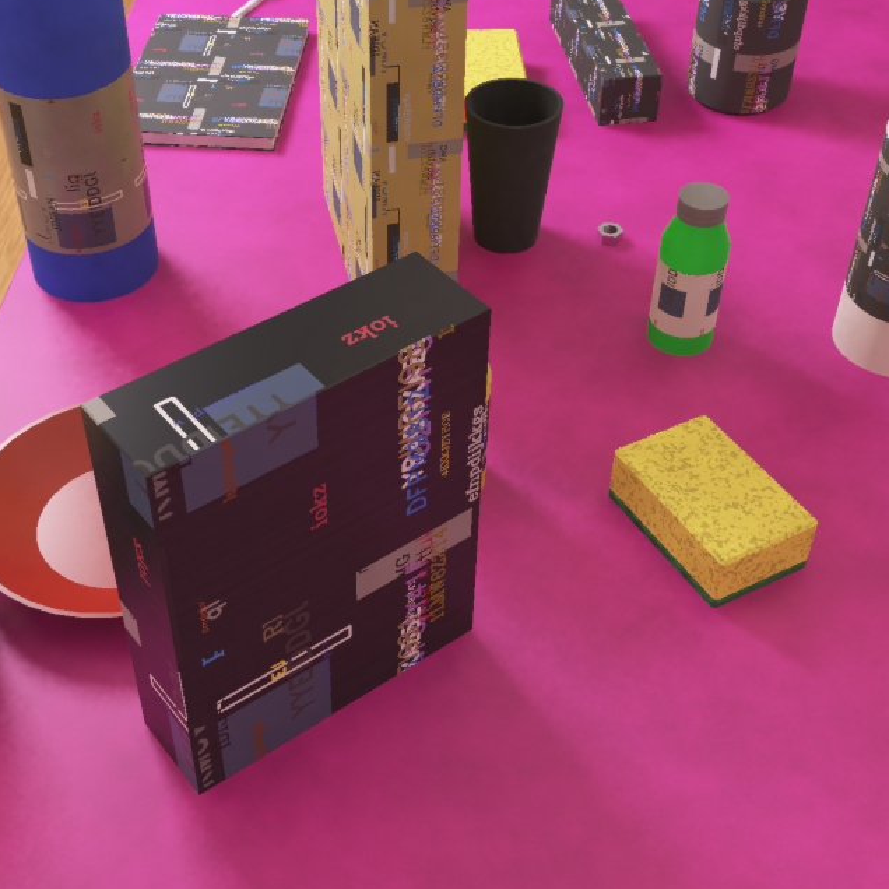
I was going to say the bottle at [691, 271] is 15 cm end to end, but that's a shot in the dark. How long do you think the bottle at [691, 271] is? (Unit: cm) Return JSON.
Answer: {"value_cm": 11.3}
